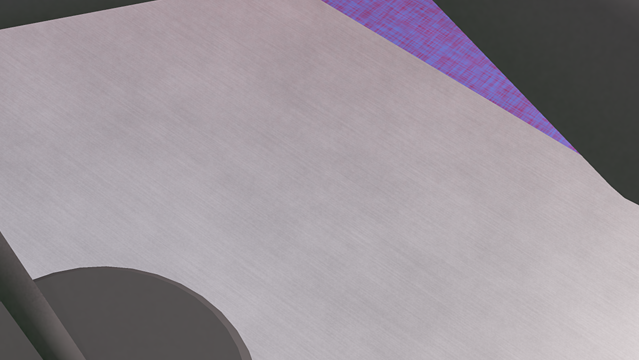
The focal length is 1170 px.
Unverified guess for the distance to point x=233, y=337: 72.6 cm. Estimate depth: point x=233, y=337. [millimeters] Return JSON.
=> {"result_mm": 446}
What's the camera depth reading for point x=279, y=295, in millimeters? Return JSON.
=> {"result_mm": 482}
